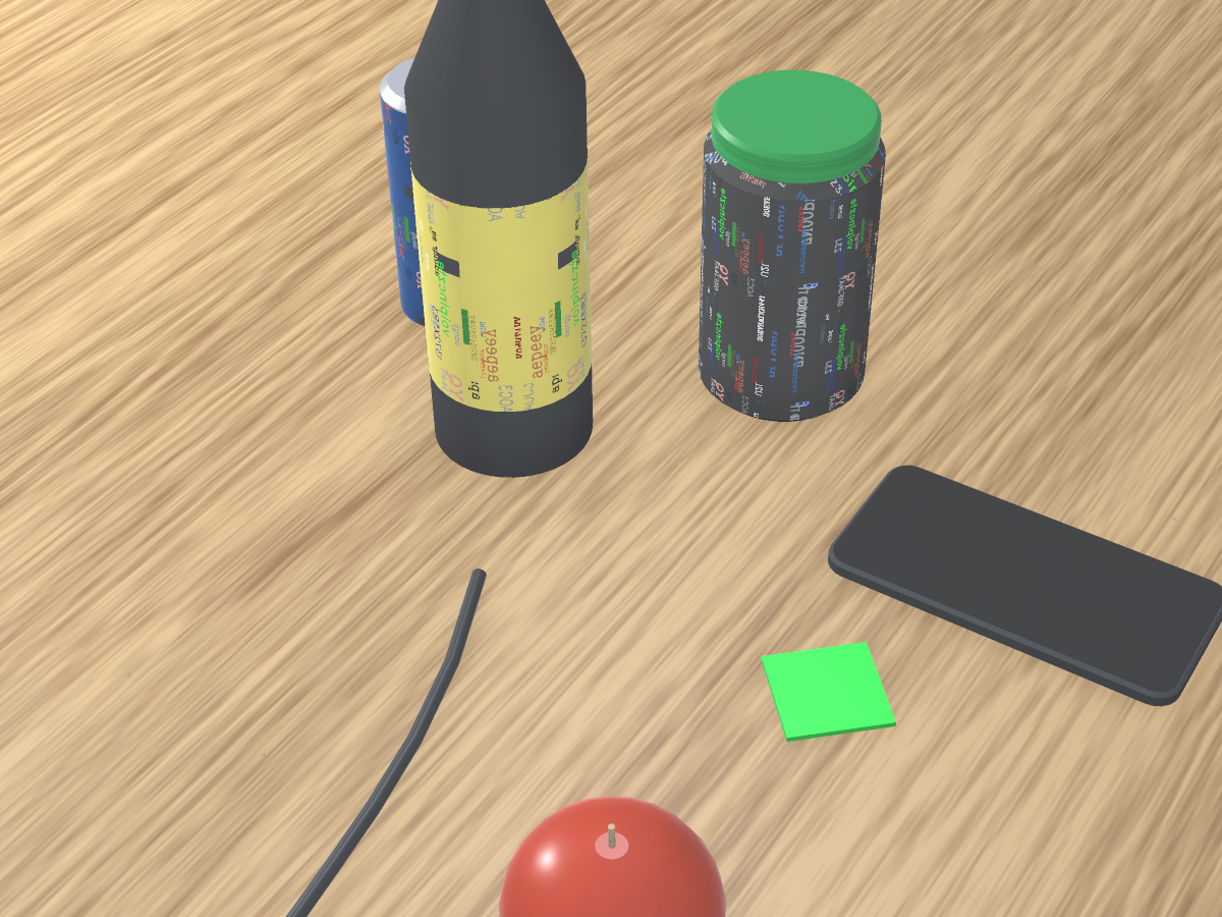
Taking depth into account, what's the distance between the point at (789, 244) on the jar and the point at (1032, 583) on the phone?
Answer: 0.182 meters.
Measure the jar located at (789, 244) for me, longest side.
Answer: 0.164 meters.
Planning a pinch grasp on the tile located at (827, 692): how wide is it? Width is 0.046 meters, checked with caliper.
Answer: 0.046 meters.
